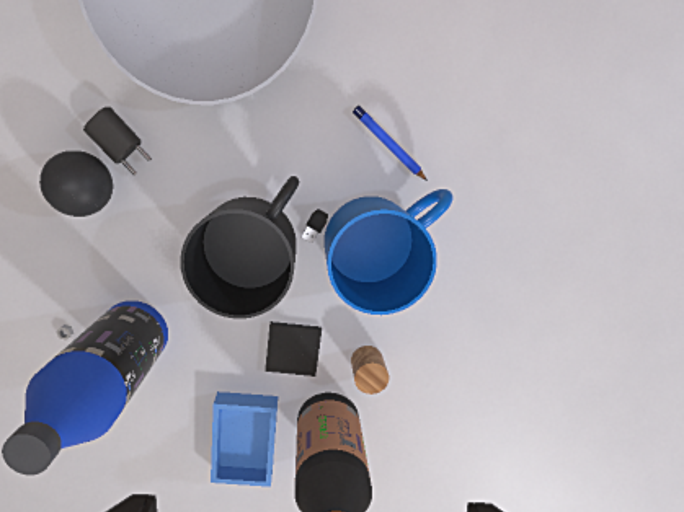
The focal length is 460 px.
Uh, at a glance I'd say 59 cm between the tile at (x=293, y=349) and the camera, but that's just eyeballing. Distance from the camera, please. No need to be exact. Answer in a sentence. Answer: The depth of the tile at (x=293, y=349) is 46 cm.
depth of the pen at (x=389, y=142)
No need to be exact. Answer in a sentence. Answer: Along the camera's viewing axis, the pen at (x=389, y=142) is 41 cm out.
